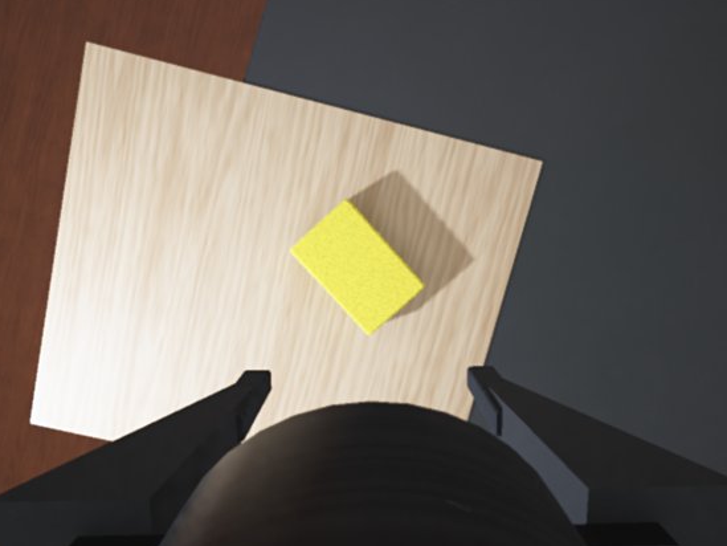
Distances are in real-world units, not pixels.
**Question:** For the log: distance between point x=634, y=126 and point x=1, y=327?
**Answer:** 1.286 metres

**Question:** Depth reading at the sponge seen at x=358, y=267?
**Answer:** 0.416 metres

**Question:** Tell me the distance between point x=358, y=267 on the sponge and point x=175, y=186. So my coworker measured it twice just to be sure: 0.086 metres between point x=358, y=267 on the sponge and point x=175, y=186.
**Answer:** 0.086 metres

